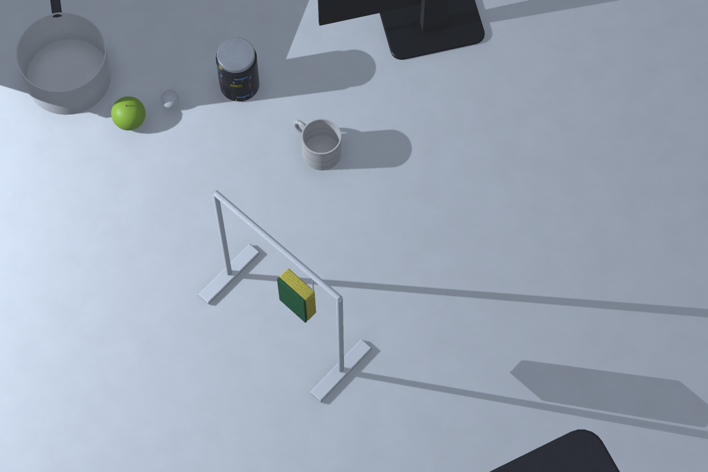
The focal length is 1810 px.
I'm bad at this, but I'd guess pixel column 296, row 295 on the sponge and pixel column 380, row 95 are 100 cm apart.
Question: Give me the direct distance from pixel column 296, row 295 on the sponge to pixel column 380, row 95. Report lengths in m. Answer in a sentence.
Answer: The distance is about 0.73m.

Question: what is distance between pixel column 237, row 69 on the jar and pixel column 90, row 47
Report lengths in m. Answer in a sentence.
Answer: That's roughly 0.4m.

